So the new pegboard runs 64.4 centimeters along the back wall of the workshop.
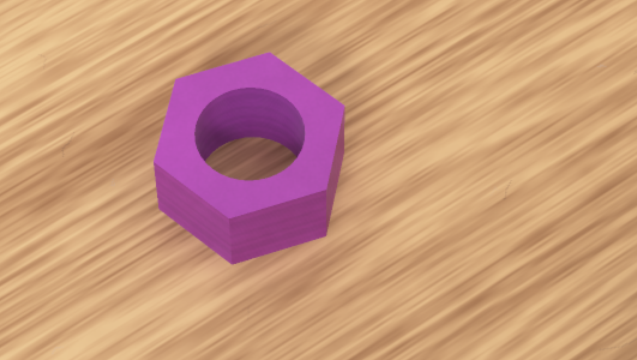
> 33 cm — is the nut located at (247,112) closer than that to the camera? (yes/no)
No.
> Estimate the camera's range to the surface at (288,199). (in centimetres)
The camera is separated from the surface at (288,199) by 42.1 cm.
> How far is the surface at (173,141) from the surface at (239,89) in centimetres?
A string stretched from the surface at (173,141) to the surface at (239,89) would measure 1.7 cm.
